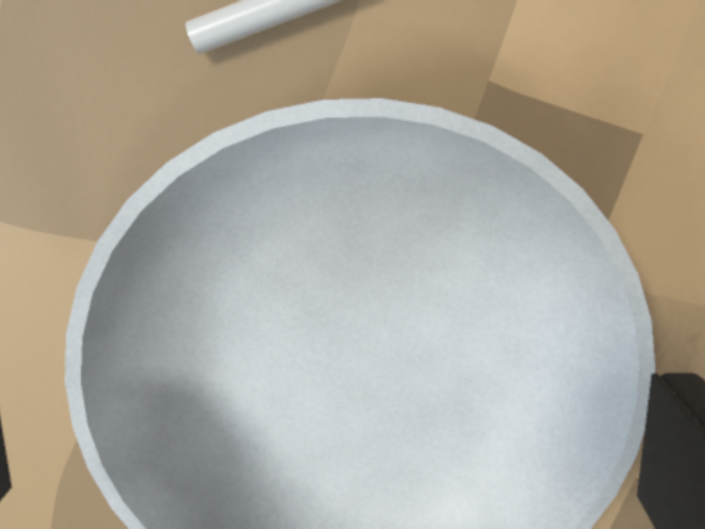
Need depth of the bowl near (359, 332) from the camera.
0.156 meters
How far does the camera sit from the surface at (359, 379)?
0.16 meters
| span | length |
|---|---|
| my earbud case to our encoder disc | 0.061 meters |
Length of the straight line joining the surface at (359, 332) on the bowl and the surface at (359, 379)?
0.011 meters
